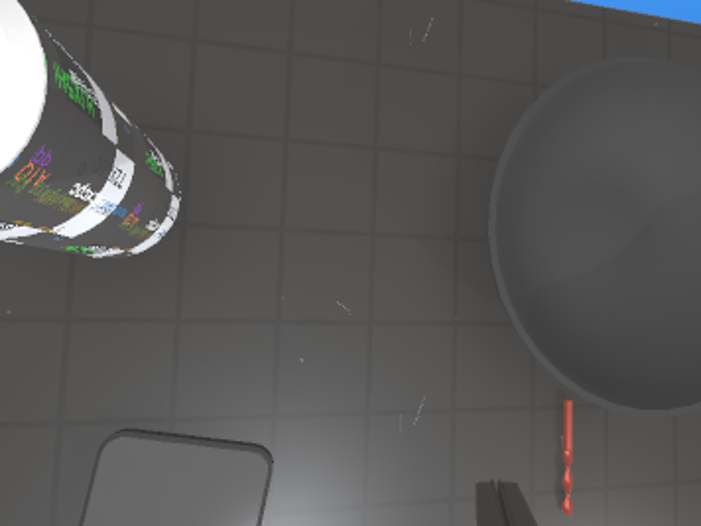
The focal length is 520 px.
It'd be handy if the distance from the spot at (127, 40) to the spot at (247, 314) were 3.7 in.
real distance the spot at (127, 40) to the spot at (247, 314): 5.1 in.
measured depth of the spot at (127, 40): 9.5 in.
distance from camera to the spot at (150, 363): 9.2 in.
